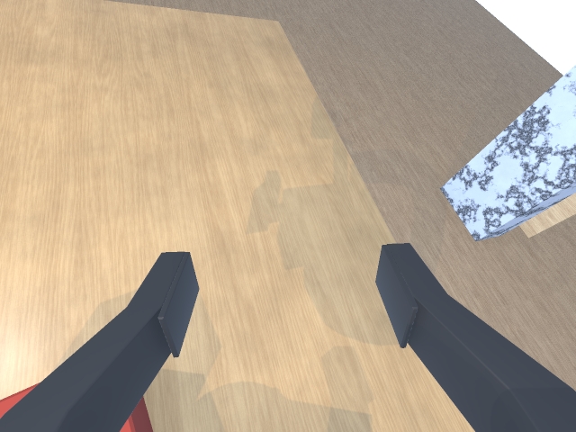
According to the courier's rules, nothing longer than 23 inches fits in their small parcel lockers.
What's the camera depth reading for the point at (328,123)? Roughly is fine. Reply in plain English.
Measured from the camera, the point at (328,123) is 16 inches away.
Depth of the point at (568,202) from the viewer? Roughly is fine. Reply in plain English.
The point at (568,202) has a depth from the camera of 59 inches.
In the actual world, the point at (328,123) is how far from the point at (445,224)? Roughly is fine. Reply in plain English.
A straight line from the point at (328,123) to the point at (445,224) would be 56 inches long.
